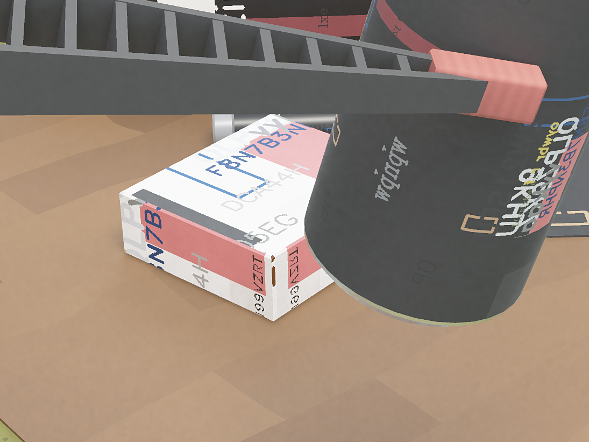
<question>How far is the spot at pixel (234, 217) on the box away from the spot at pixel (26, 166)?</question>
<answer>13.4 cm</answer>
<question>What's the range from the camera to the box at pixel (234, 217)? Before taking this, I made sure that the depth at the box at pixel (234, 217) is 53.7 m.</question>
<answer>I think there's been a mix-up: it looks like 53.7 cm, not 53.7 m.</answer>
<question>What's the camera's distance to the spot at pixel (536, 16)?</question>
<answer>28.2 cm</answer>
